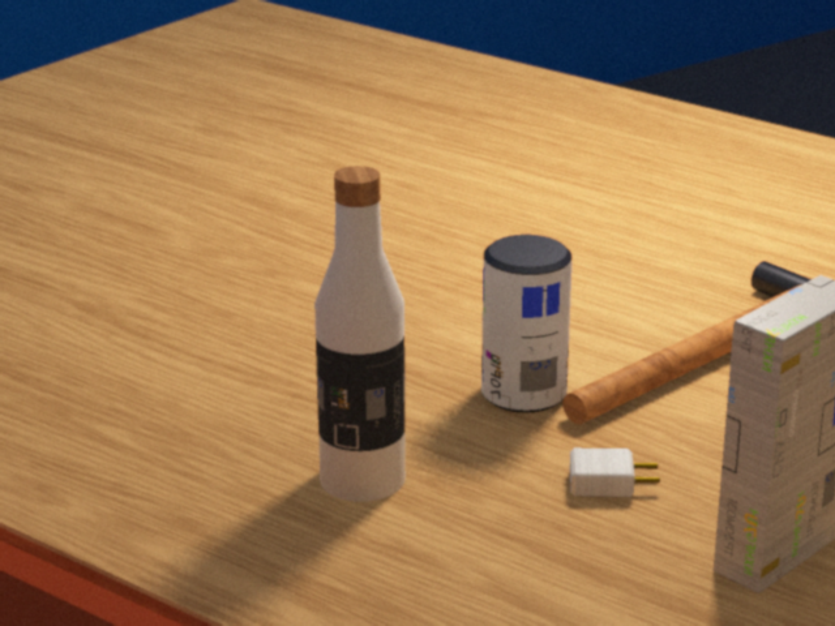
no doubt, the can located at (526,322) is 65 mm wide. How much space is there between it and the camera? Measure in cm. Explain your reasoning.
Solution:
Real size = 6.5 cm (your figure)
Edge pixels: (483, 323), (569, 324)
Size in pixels = sqrt((569 - 483)^2 + (324 - 323)^2) = 86 px
Focal length: about 1830 px
Distance from the camera = focal length * real size / size in pixels = 1830 * 6.5 / 86 = 138.3 cm
